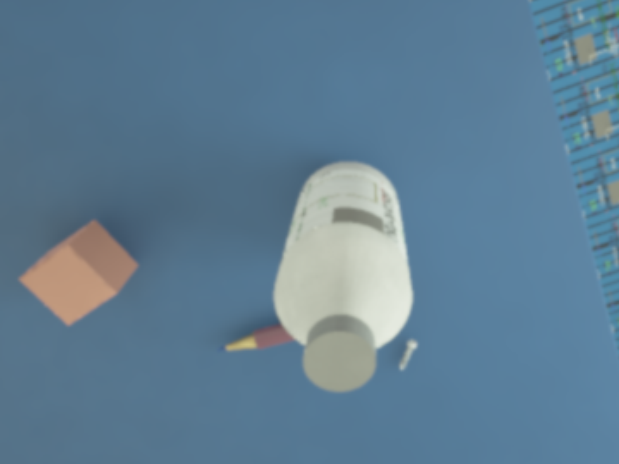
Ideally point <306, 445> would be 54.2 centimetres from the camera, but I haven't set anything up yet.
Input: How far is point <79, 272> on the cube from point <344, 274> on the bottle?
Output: My estimate is 19.5 centimetres.
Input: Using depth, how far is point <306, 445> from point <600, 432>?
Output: That's roughly 24.1 centimetres.
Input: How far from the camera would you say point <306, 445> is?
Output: Its depth is about 48.5 centimetres.
